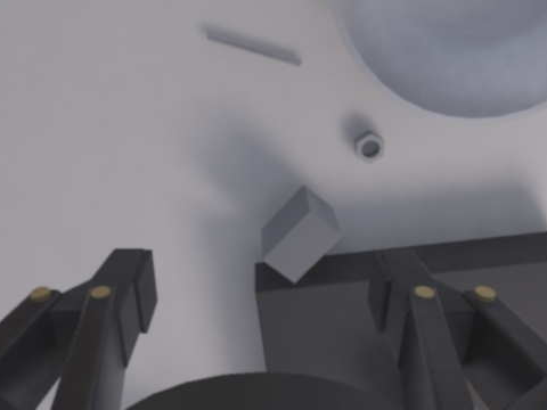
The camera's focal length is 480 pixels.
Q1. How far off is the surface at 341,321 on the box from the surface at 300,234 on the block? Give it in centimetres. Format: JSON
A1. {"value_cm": 5.7}

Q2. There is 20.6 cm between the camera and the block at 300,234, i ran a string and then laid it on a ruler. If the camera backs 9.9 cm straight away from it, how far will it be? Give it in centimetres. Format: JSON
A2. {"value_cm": 30.5}

